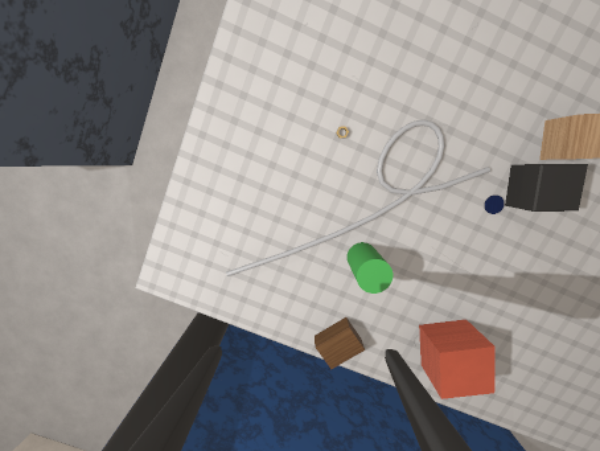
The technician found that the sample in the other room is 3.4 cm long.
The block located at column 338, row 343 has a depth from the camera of 29.8 cm.
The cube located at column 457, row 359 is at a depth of 27 cm.
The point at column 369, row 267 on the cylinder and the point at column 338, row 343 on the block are 9.8 cm apart.
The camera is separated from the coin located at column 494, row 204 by 29 cm.
